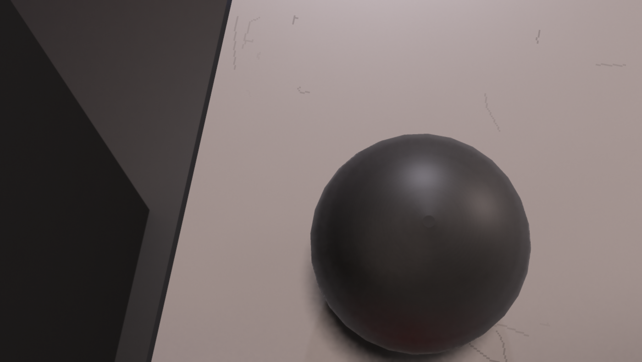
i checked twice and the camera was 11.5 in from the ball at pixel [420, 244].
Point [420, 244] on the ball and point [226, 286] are 3 in apart.
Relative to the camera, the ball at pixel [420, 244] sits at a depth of 11.5 in.
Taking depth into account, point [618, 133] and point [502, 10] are 2 in apart.
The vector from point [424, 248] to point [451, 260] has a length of 0.3 in.
